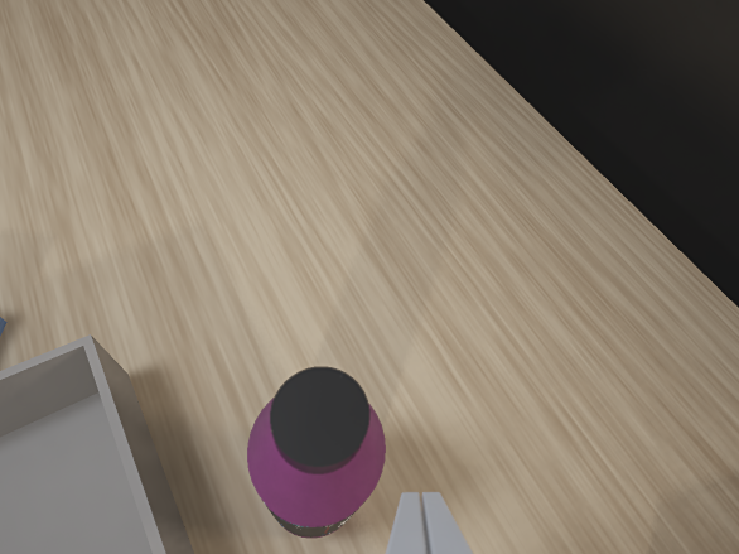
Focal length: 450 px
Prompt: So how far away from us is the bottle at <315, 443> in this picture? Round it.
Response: Close to 13 centimetres.

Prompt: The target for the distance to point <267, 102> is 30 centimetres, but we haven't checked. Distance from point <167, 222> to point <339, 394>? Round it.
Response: My estimate is 26 centimetres.

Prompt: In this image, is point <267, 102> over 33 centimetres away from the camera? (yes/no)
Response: Yes.

